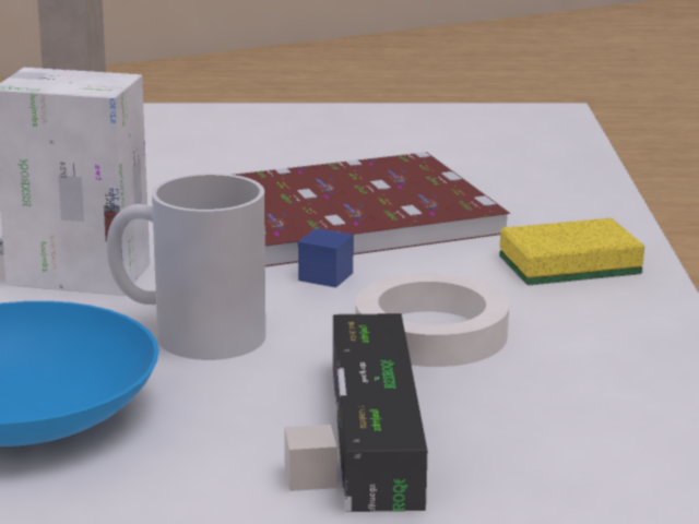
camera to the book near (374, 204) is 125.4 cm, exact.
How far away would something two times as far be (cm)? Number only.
250.8
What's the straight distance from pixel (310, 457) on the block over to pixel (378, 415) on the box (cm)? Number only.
4.5
